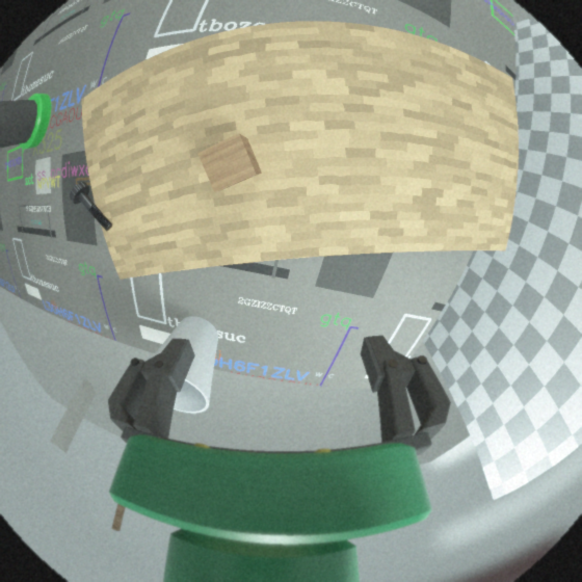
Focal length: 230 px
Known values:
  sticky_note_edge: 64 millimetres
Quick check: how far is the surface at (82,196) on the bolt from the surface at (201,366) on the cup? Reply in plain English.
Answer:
Measured in 3D, the distance from the surface at (82,196) on the bolt to the surface at (201,366) on the cup is 254 millimetres.
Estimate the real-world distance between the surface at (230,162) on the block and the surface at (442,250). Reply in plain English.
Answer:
Straight-line distance, the surface at (230,162) on the block to the surface at (442,250): 256 millimetres.
